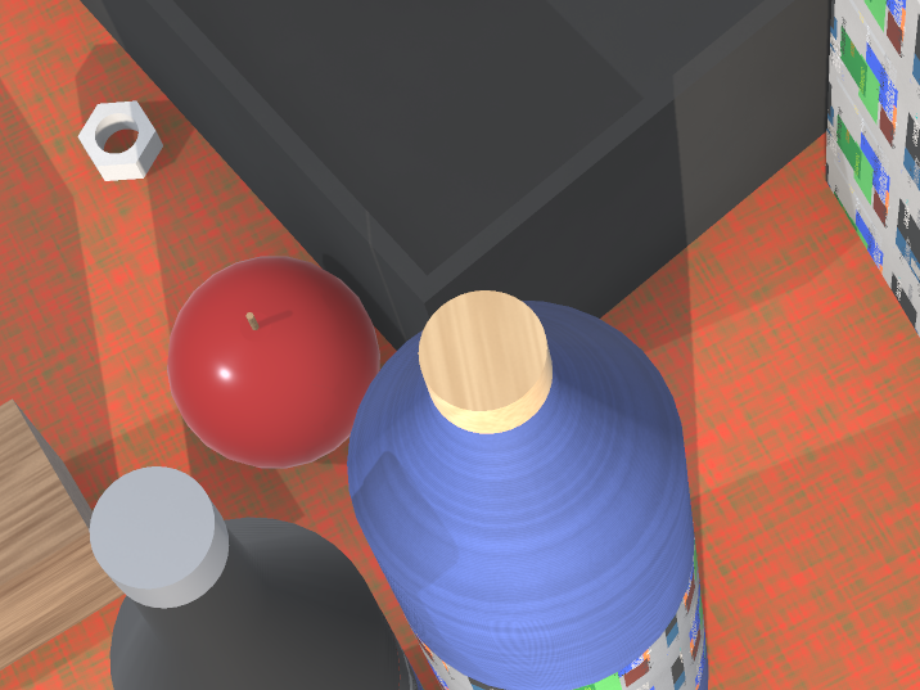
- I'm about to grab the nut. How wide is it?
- About 25 millimetres
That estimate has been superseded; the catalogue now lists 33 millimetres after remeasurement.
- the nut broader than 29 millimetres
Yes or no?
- Yes
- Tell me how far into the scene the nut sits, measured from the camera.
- About 1296 millimetres
